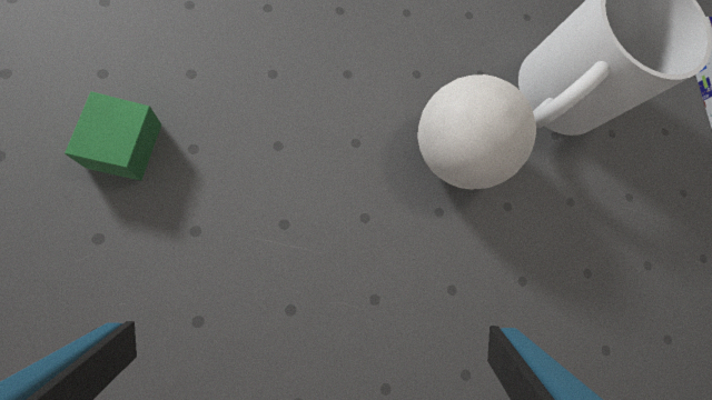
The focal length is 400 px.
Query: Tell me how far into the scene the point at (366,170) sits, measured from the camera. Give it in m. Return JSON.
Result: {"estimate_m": 0.255}
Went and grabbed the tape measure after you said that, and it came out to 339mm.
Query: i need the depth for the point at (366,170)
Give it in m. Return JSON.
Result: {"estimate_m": 0.339}
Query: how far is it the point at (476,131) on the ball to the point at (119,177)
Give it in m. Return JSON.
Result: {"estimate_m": 0.263}
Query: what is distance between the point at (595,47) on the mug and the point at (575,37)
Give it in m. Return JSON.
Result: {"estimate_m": 0.022}
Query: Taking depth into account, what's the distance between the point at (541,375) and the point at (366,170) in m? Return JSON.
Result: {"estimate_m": 0.252}
